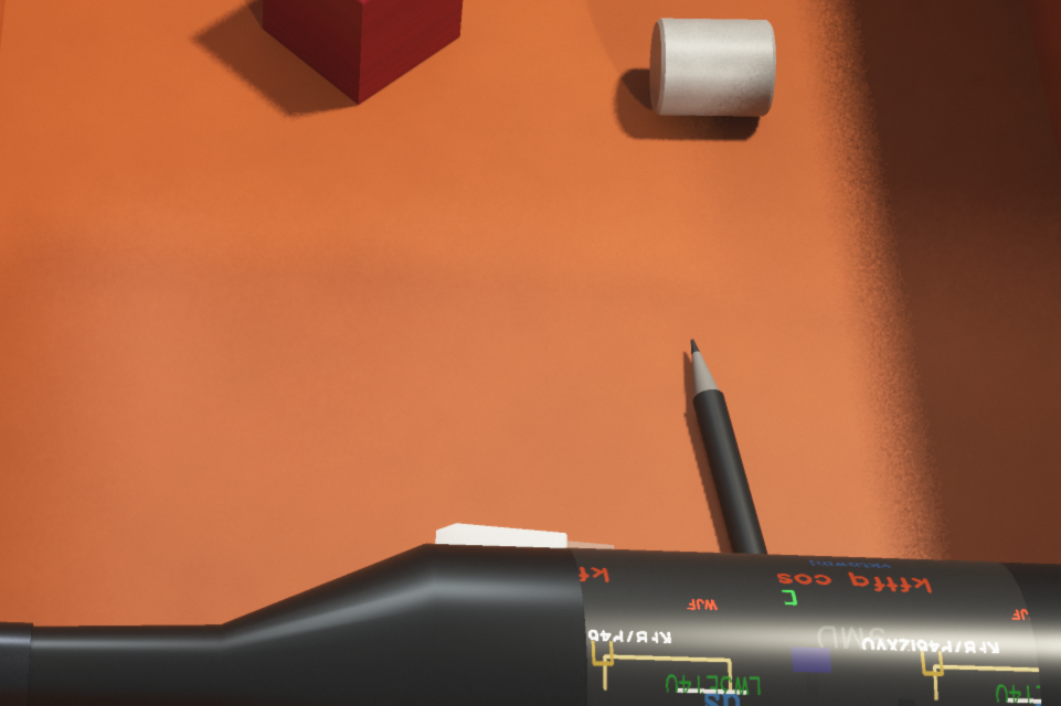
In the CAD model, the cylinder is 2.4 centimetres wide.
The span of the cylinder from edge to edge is 2.4 centimetres.
